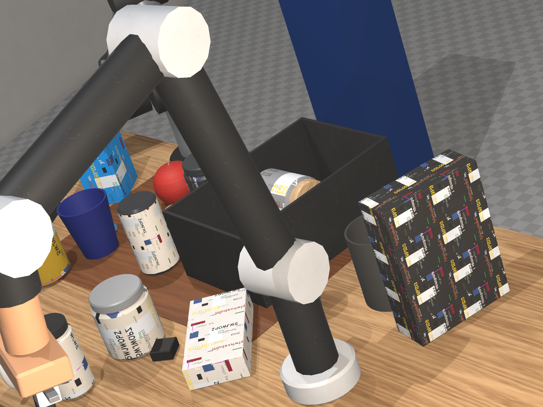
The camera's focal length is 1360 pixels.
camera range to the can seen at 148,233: 7 ft.
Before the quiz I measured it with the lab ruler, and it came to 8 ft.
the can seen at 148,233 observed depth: 8 ft.
